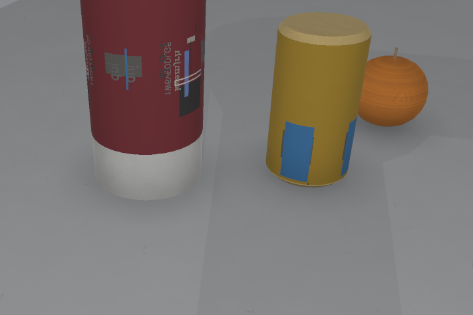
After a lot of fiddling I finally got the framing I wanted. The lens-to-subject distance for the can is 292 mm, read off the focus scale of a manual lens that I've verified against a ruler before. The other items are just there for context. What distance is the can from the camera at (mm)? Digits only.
292
